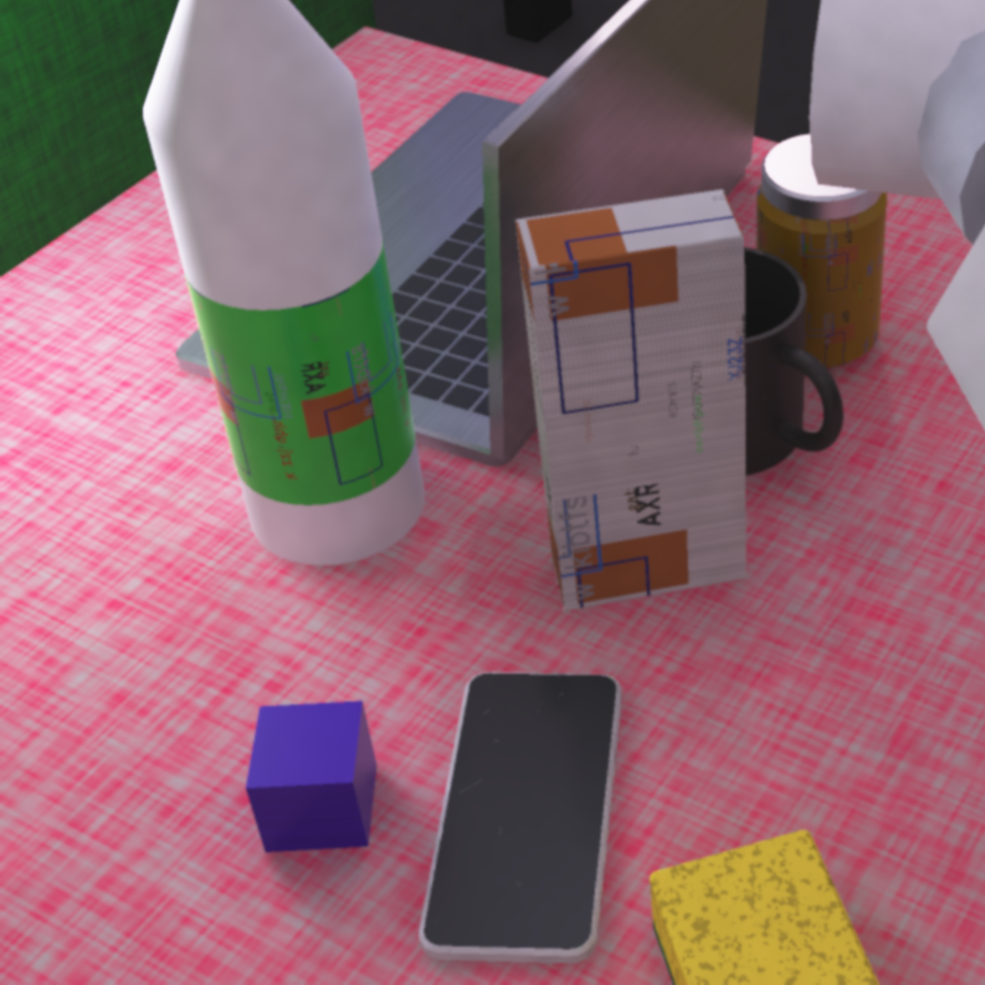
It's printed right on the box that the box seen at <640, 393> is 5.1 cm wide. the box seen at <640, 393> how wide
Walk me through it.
Real size: about 5.1 cm (your figure)
Answer: 5.1 cm
